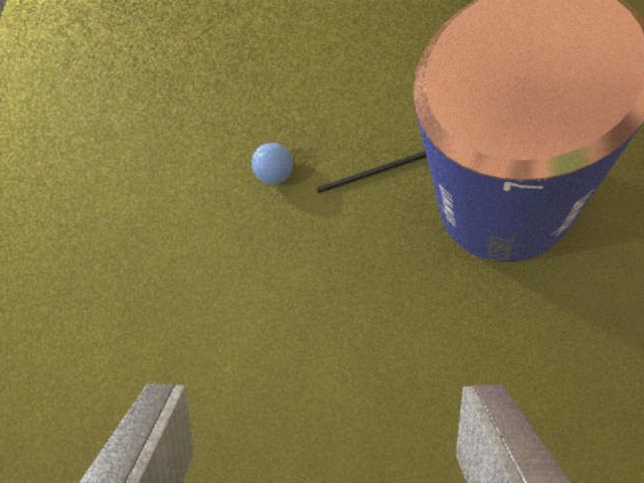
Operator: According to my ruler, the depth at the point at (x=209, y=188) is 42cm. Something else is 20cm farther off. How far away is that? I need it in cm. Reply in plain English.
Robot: It works out to 62cm.
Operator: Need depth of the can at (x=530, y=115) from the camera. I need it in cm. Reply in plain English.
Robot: The distance between the lens and the can at (x=530, y=115) is 17.3cm.
